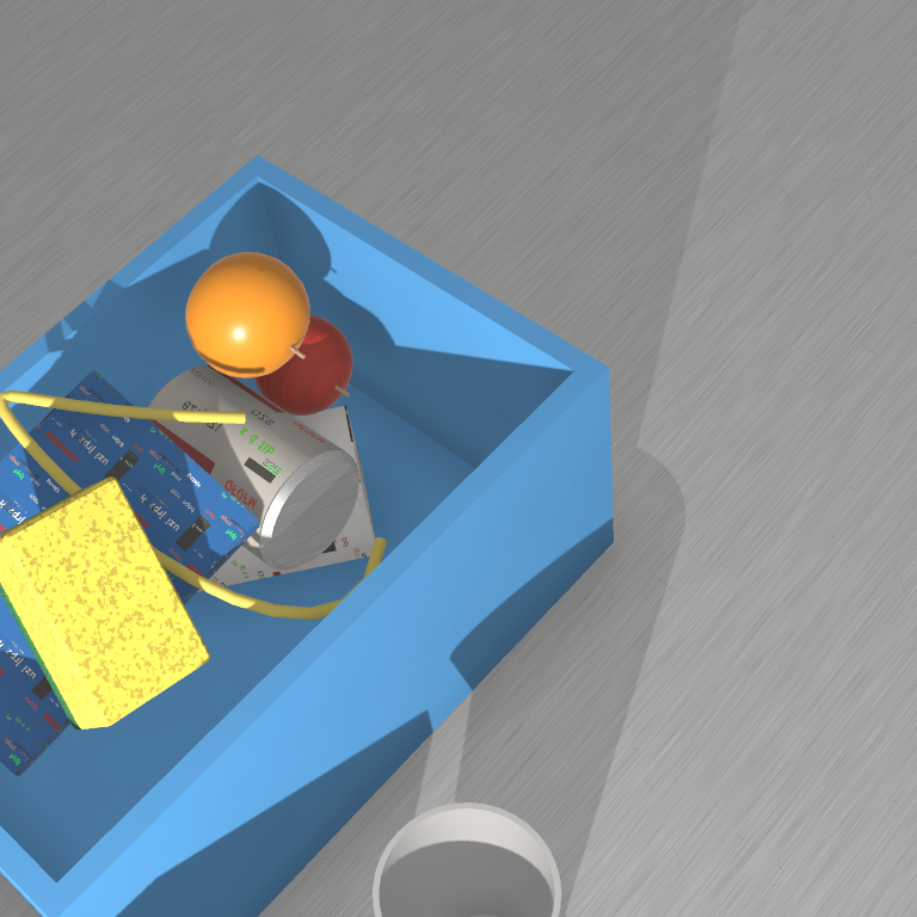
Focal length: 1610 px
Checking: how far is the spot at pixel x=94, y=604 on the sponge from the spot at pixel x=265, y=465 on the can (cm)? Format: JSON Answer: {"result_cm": 13.1}
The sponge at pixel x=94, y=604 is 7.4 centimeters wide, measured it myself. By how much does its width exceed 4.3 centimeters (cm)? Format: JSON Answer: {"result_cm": 3.1}
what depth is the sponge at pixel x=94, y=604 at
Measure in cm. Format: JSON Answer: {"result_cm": 76.3}
